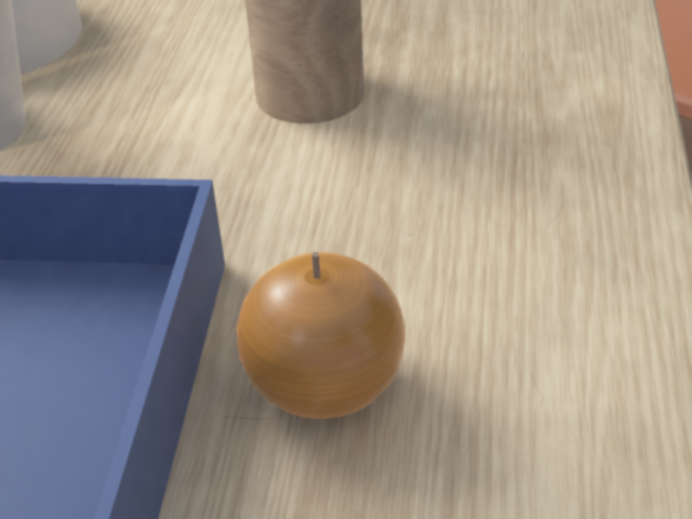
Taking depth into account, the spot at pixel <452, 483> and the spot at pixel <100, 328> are 157 mm apart.
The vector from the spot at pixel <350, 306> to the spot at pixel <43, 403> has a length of 127 mm.
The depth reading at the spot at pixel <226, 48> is 599 mm.
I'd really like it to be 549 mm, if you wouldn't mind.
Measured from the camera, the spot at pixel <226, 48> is 599 mm away.
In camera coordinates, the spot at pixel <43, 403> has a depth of 392 mm.
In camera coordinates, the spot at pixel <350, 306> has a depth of 354 mm.
